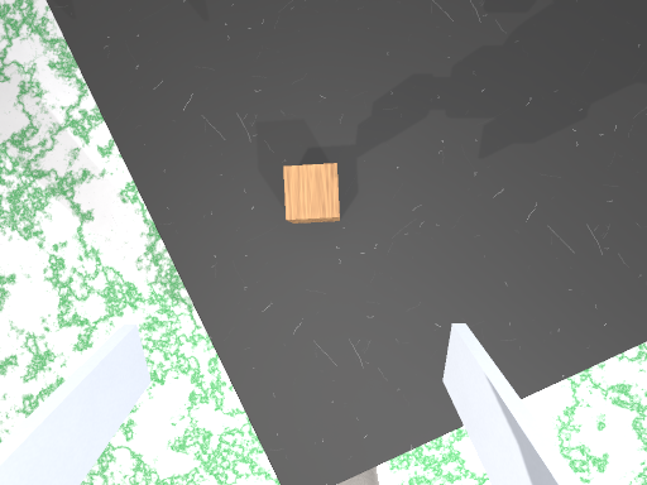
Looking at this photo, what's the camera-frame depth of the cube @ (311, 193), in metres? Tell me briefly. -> The depth of the cube @ (311, 193) is 0.266 m.
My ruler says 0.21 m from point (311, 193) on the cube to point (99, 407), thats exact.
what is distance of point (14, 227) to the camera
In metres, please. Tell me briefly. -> In camera coordinates, point (14, 227) has a depth of 1.005 m.
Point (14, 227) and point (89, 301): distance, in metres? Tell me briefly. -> The distance from point (14, 227) to point (89, 301) is 0.348 m.
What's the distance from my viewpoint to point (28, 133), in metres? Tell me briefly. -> The distance between the lens and point (28, 133) is 1.004 m.
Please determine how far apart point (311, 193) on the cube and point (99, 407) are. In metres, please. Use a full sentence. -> The 3D distance between point (311, 193) on the cube and point (99, 407) comes to 0.21 m.
